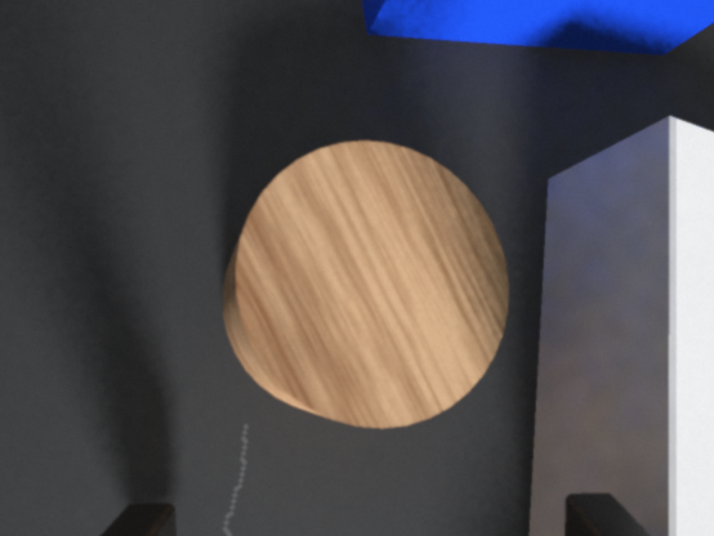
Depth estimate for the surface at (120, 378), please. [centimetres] Around 9.3 centimetres.
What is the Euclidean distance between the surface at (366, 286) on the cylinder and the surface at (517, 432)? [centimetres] Around 5.9 centimetres.
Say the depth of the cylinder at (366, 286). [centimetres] Around 7.9 centimetres.
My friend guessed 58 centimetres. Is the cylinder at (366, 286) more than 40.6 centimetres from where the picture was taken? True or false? False.
